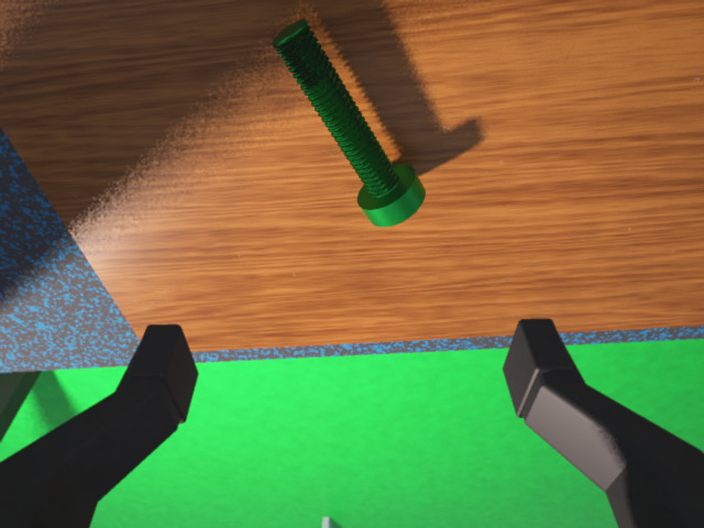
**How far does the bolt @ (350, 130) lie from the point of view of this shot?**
About 0.193 meters.

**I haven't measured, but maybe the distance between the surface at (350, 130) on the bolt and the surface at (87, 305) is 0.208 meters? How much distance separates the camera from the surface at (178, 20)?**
About 0.186 meters.

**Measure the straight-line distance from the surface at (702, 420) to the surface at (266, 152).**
About 2.637 meters.

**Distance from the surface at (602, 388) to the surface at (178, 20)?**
About 2.199 meters.

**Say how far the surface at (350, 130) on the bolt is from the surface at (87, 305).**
About 0.219 meters.

